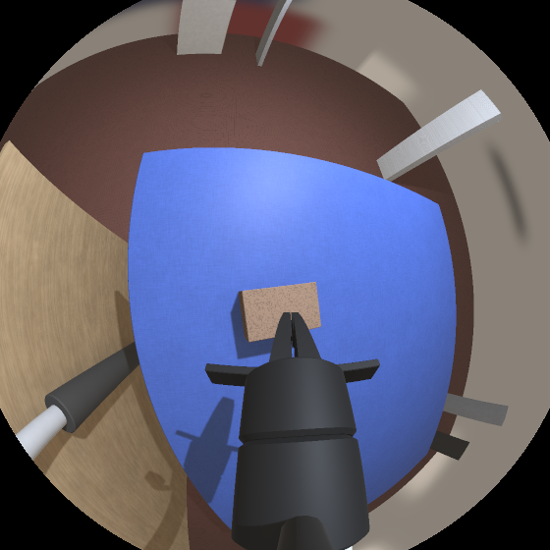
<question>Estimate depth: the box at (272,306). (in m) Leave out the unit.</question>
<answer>0.256</answer>
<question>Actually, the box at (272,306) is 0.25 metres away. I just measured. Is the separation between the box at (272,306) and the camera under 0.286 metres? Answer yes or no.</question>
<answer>Yes.</answer>
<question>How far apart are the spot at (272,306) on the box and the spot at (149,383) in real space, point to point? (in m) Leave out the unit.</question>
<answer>0.226</answer>
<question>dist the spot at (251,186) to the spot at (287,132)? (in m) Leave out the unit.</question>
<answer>1.275</answer>
